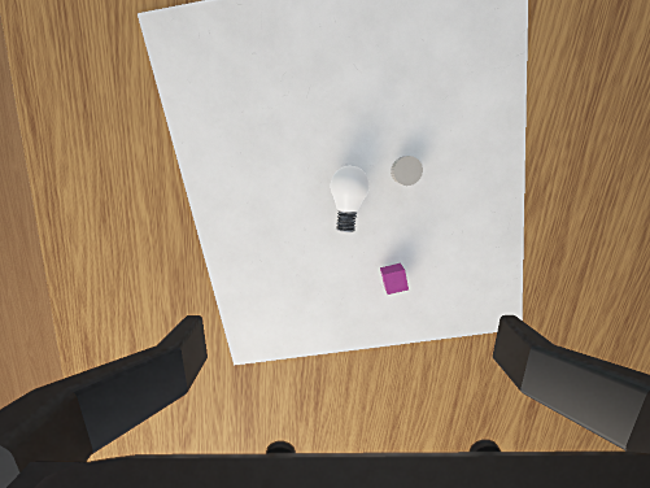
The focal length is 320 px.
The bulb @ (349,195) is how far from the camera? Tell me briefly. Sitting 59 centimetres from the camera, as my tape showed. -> The bulb @ (349,195) has a depth from the camera of 59 centimetres.
